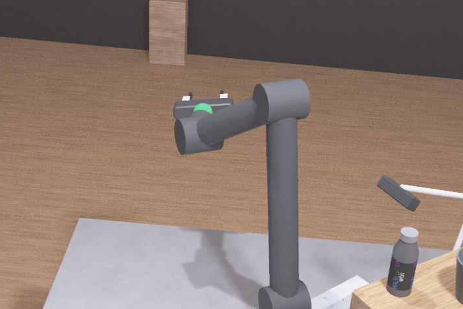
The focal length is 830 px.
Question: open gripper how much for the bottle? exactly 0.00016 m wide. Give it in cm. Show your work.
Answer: 0.00016 m can't be right, so I'll go by the picture.
Depth ~ 143.3 cm
Endpoints: (391, 259), (416, 264)
Span in pixels = sqrt((416 - 391)**2 + (264 - 259)**2) = 25 px
Actual span = depth * span in pixels / focal length = 143.3 * 25 / 830 = 4.3 cm
